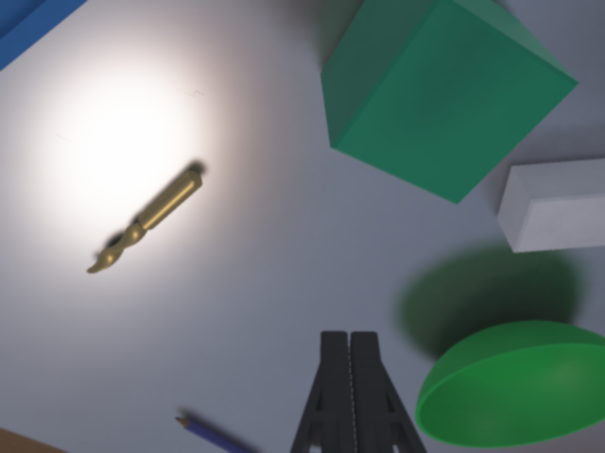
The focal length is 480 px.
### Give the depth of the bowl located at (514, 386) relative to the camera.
367 mm

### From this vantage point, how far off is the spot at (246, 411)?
396 mm

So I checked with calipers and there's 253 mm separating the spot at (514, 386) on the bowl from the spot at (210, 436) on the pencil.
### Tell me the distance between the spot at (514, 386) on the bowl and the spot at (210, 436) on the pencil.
253 mm

